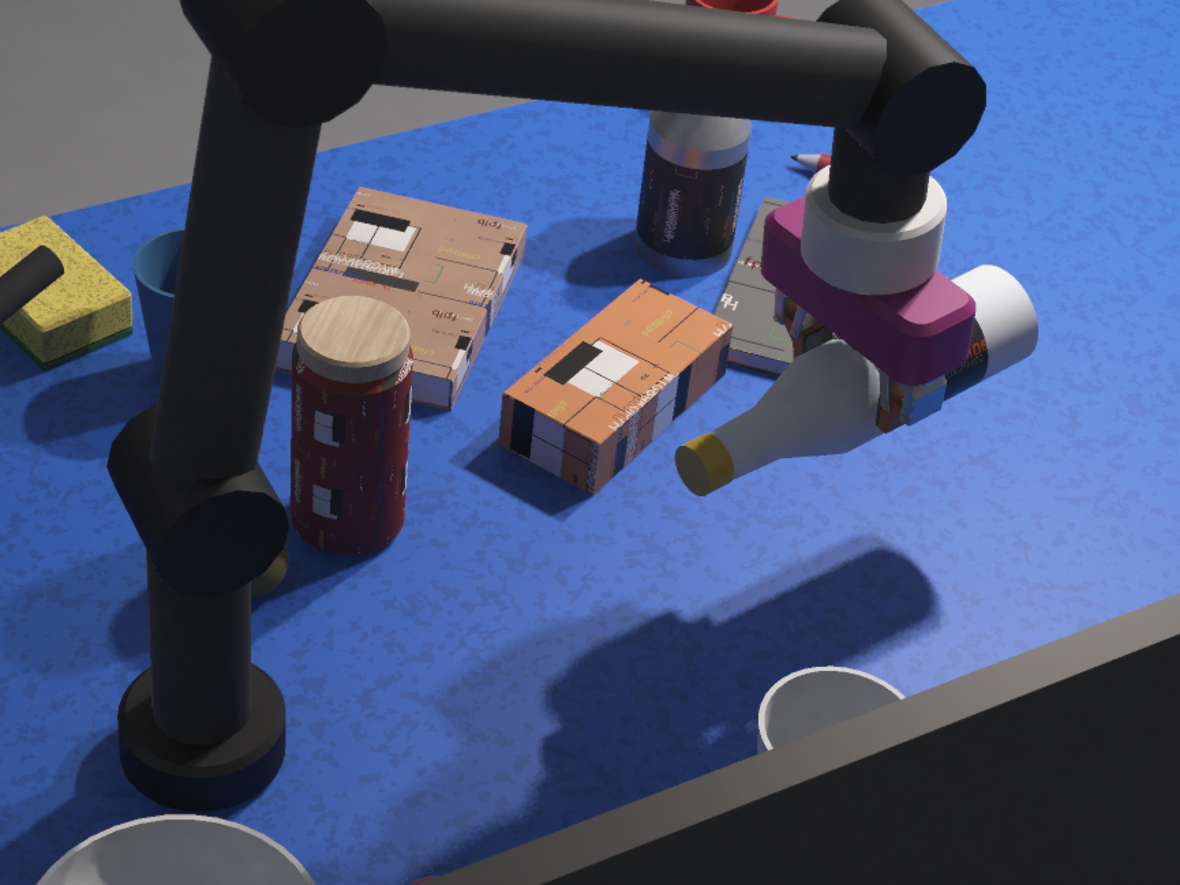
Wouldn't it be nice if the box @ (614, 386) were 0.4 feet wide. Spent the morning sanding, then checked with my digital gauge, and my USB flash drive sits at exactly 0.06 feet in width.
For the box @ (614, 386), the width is 0.3 feet.
